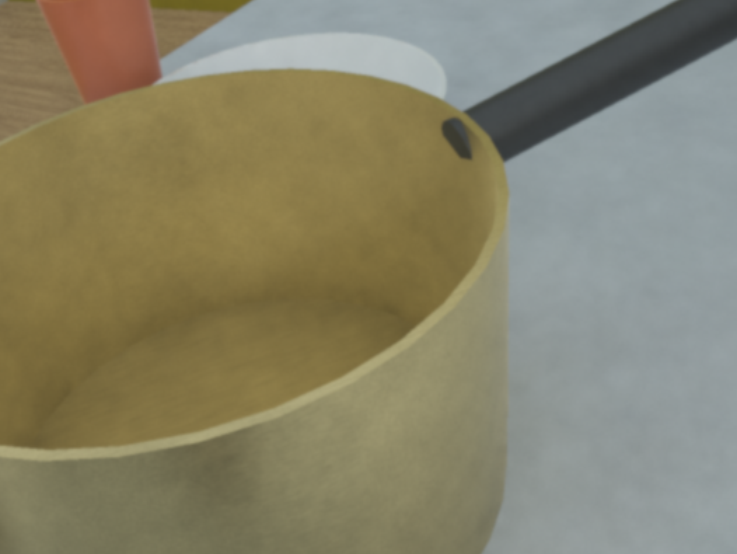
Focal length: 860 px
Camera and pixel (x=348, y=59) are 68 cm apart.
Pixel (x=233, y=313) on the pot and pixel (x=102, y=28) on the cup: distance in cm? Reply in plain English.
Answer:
I get 26 cm.
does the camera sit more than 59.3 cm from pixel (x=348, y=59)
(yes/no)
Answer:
Yes.
